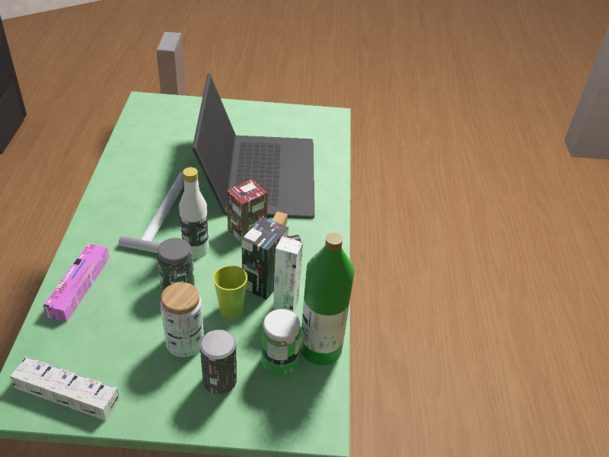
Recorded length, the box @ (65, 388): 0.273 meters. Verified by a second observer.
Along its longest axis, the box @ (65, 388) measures 0.273 meters.
